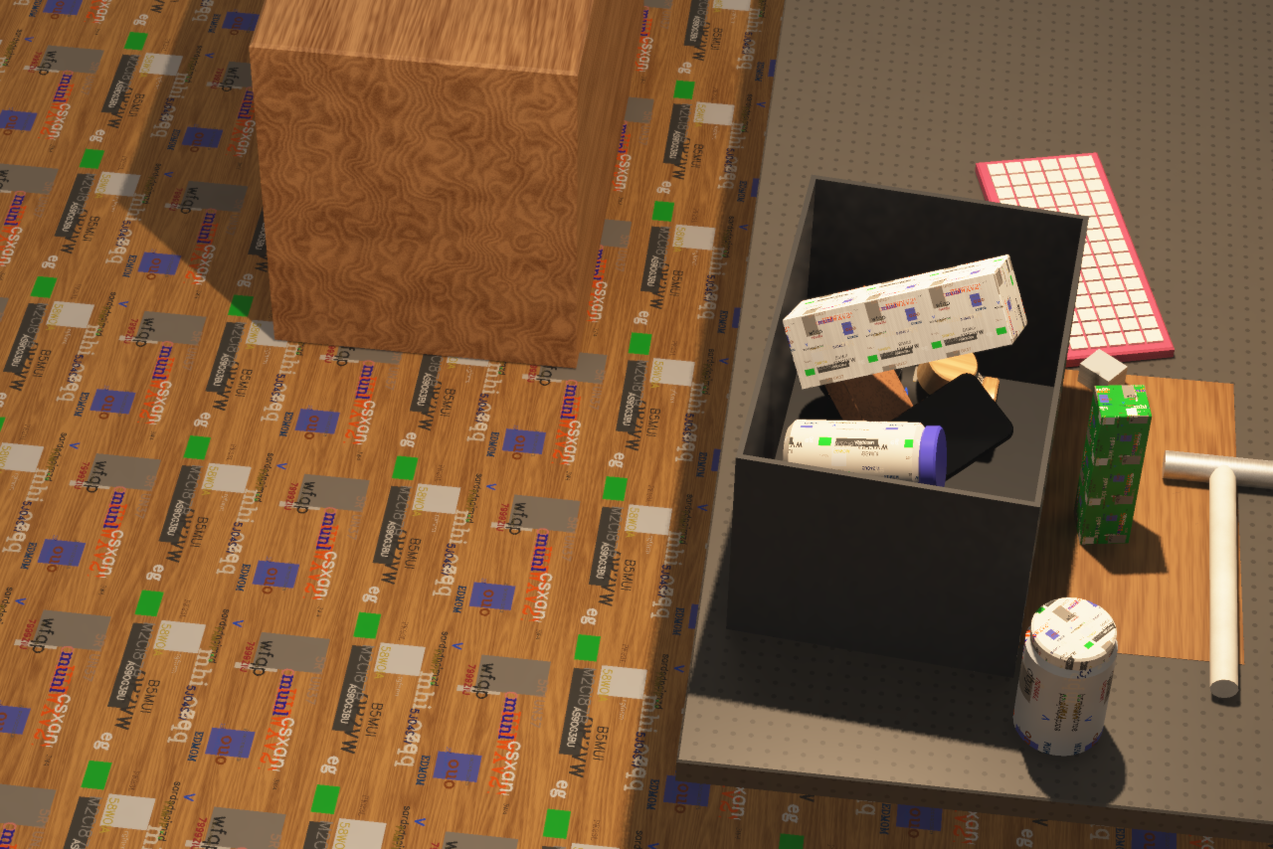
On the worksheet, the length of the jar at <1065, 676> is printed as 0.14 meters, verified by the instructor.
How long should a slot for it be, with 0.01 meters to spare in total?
It works out to 0.15 meters.
